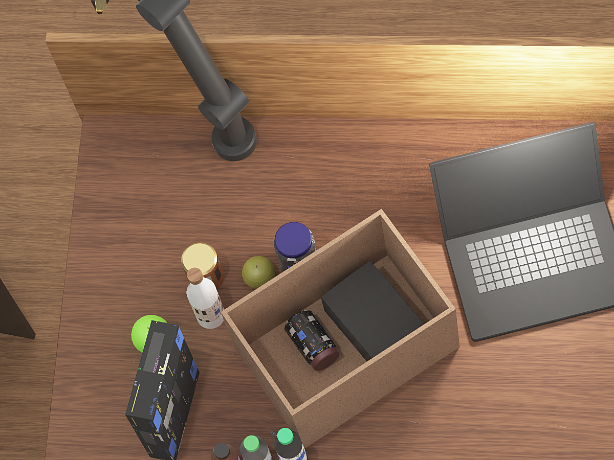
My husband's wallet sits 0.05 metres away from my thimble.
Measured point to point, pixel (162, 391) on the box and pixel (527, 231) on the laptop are 0.86 metres apart.
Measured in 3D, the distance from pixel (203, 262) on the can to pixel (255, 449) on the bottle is 0.42 metres.
